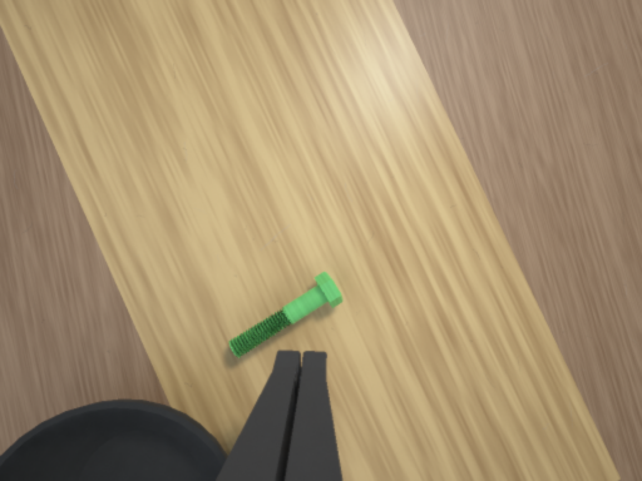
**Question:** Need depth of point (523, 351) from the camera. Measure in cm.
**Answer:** Roughly 22.6cm from the viewpoint.

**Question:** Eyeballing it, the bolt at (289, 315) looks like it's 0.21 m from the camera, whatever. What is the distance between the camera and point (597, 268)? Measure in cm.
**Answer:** 23.6cm.

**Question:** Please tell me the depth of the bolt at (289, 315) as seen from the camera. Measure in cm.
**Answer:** Its depth is about 19.8cm.

